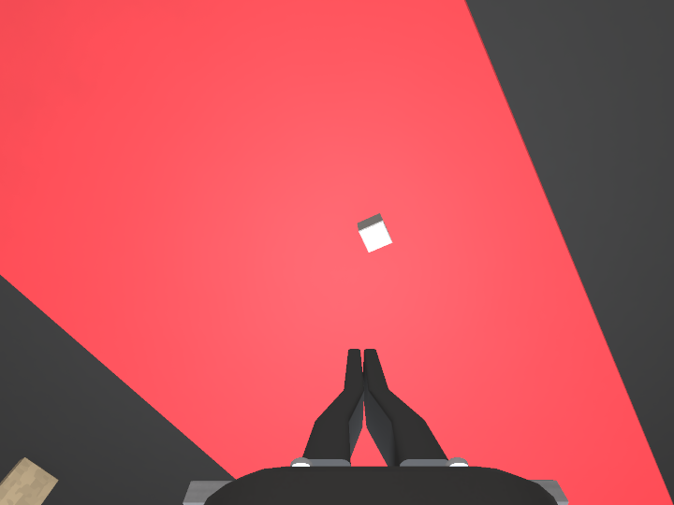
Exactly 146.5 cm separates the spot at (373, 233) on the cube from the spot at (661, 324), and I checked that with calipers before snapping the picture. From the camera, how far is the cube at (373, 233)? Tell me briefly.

The camera is 42.4 cm from the cube at (373, 233).

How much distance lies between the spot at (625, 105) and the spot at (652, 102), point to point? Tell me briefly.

7.1 cm

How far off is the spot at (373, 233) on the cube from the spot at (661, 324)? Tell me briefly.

I get 146.5 cm.

